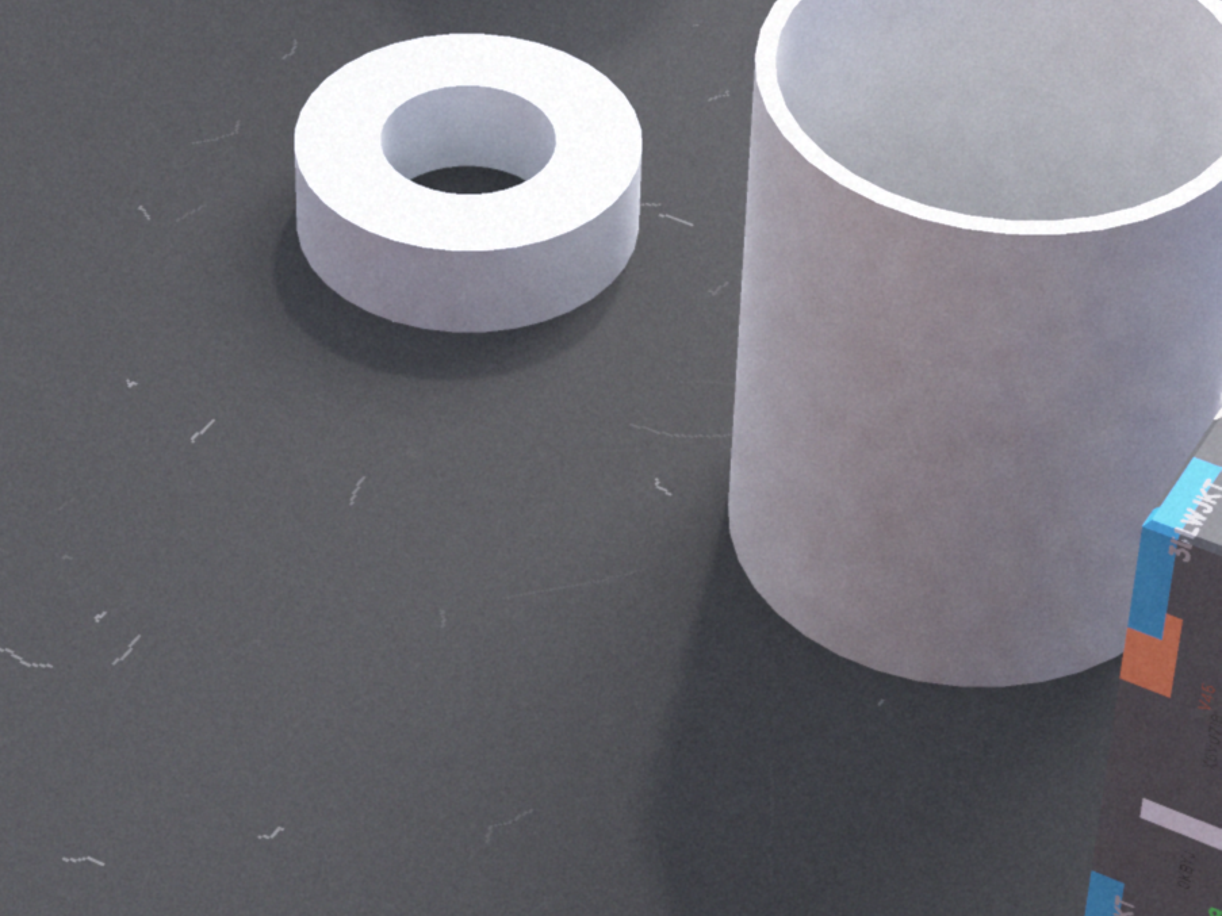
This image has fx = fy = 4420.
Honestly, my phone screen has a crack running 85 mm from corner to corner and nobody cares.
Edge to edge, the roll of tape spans 61 mm.
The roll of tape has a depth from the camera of 777 mm.
